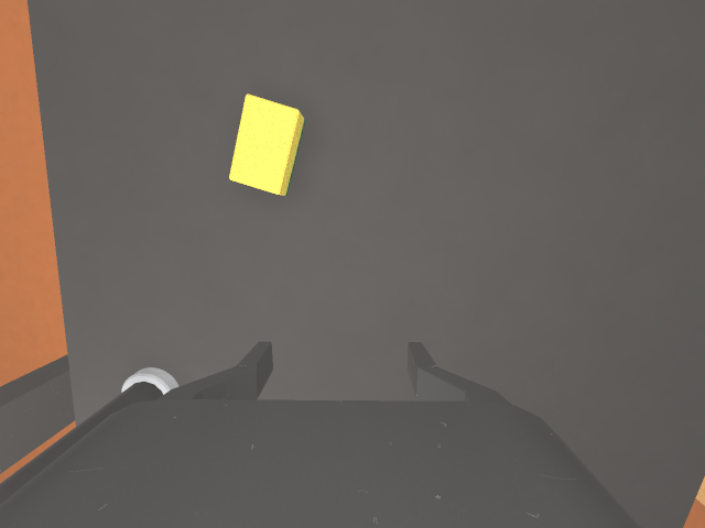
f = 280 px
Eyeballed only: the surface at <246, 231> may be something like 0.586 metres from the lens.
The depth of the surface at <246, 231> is 0.412 metres.
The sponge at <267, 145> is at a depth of 0.35 metres.
